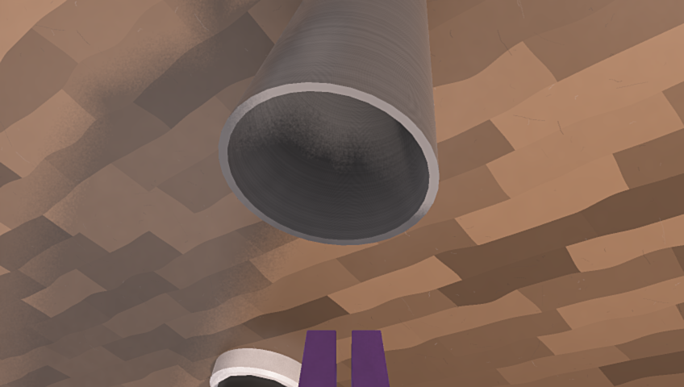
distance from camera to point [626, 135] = 11.7 inches.
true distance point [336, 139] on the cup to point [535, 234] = 6.5 inches.
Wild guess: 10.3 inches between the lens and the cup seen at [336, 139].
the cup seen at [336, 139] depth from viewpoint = 9.8 inches.
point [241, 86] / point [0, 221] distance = 9.3 inches.
